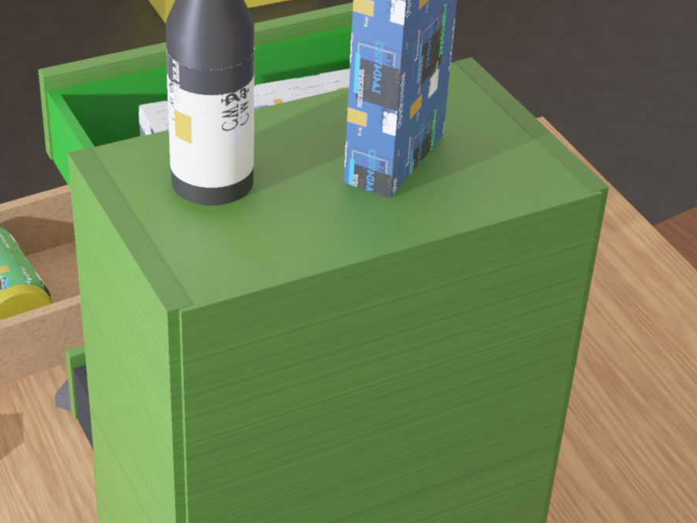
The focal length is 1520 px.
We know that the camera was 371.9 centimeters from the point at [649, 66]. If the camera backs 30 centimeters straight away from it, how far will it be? Going by the figure you gave, it's 401.9 centimeters.
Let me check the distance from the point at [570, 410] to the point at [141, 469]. It comes to 62.5 centimeters.
